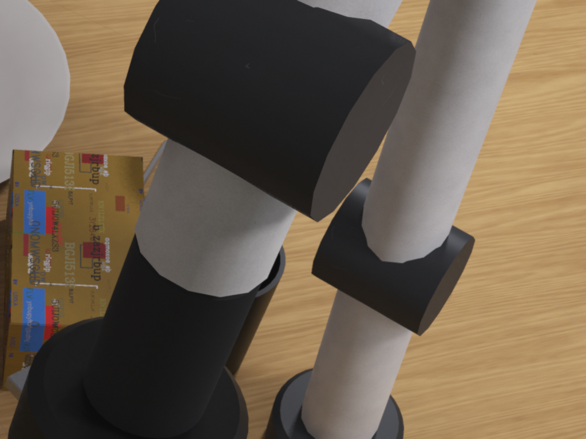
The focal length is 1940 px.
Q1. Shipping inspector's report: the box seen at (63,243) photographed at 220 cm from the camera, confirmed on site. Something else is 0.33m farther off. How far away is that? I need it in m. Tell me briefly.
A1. That would be 2.53m.

